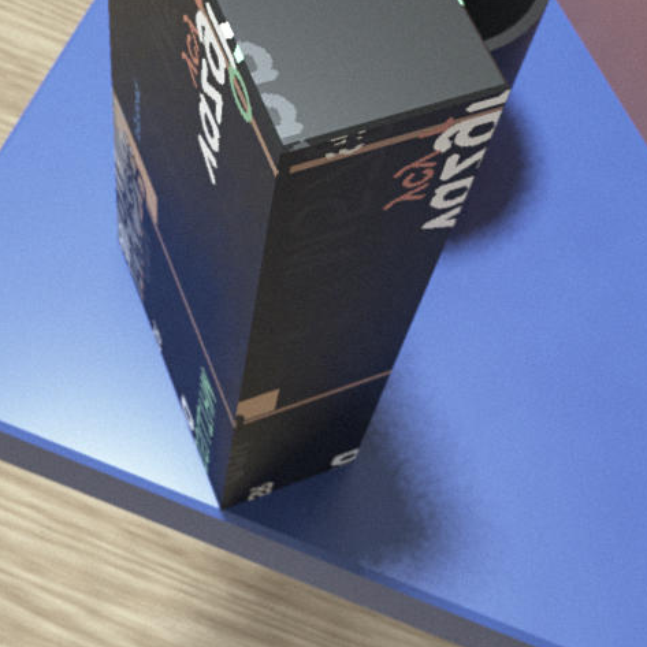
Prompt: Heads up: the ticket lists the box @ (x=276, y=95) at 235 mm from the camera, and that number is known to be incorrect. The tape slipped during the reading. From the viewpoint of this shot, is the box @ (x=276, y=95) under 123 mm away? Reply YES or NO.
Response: NO.

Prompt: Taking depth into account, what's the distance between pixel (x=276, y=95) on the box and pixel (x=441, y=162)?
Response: About 32 mm.

